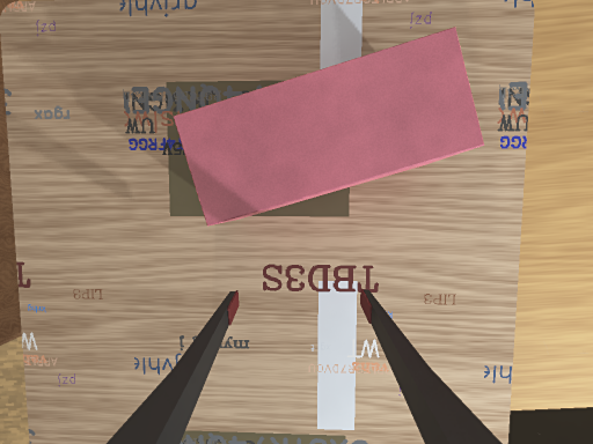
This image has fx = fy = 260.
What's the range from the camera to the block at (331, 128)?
Looks like 0.129 m.

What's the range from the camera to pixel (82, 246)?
The depth is 0.204 m.

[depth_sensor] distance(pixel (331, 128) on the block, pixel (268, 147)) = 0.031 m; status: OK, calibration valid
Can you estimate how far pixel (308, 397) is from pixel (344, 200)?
0.149 m

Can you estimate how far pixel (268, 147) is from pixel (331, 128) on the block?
From what you told me, 0.031 m.

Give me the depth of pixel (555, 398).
That's 0.187 m.

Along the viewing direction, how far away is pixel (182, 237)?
0.188 m from the camera.

